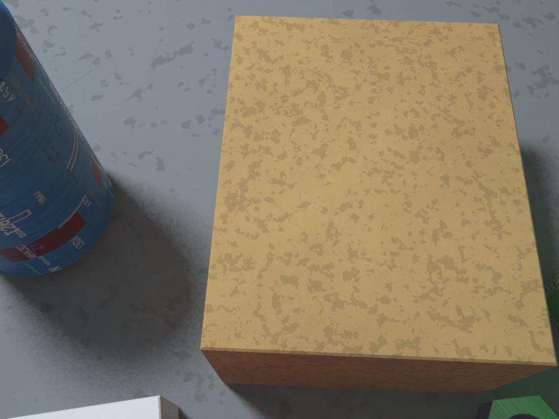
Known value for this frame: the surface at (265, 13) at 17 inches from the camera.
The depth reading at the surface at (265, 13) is 17 inches.
